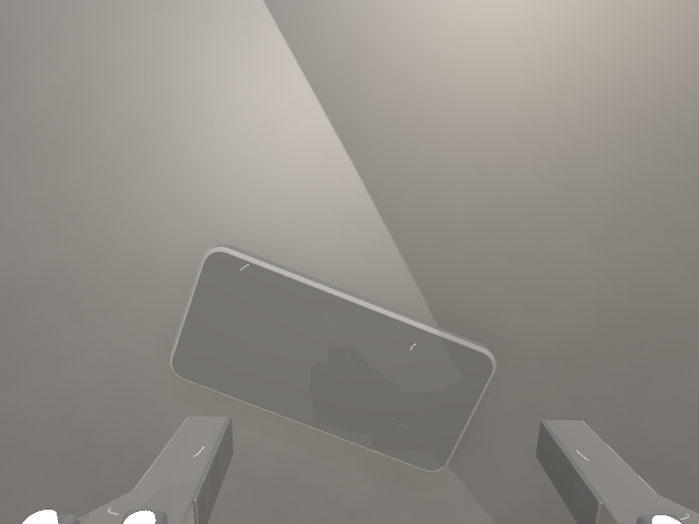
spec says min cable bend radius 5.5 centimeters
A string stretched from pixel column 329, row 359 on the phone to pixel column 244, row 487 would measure 9.2 centimeters.
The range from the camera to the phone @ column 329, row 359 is 22.1 centimeters.
